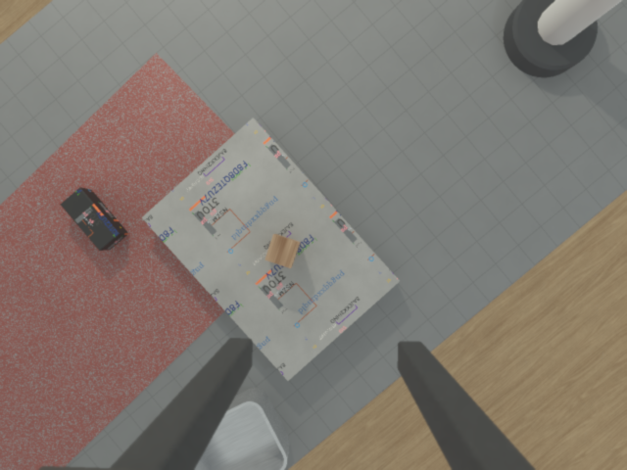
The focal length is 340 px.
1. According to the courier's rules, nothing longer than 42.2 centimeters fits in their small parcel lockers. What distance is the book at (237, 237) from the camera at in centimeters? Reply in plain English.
In camera coordinates, the book at (237, 237) has a depth of 35.8 centimeters.
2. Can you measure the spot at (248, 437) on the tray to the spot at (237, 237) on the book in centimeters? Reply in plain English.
A straight line from the spot at (248, 437) on the tray to the spot at (237, 237) on the book would be 22.3 centimeters long.
